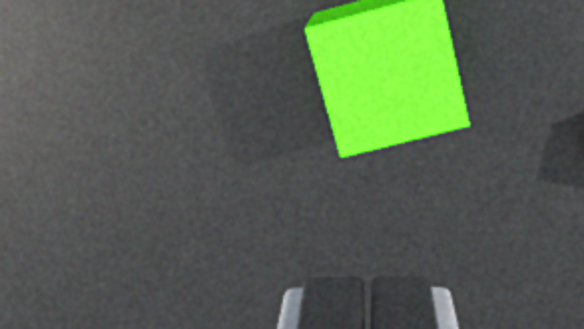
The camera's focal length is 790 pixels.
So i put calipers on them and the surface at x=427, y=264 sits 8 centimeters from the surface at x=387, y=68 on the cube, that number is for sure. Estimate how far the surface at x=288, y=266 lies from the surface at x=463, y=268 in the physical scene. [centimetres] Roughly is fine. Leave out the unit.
6
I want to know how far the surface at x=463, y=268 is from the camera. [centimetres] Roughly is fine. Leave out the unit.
26
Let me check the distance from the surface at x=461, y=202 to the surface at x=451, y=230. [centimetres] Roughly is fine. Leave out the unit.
1
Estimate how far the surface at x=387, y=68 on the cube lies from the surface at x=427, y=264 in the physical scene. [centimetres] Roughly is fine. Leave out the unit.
8
